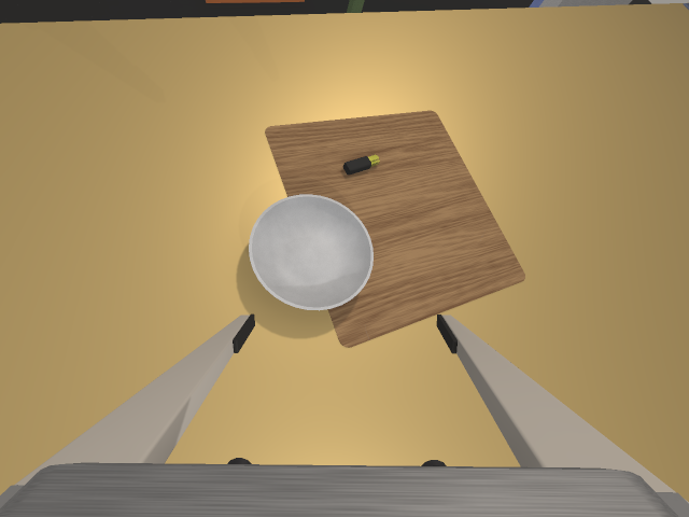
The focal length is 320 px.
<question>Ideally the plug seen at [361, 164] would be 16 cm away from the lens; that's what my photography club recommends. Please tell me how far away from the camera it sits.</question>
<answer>~41.5 cm.</answer>
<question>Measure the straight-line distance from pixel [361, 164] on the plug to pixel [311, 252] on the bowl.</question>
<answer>~14 cm.</answer>
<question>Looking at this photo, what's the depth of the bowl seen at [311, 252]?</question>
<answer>~36 cm.</answer>
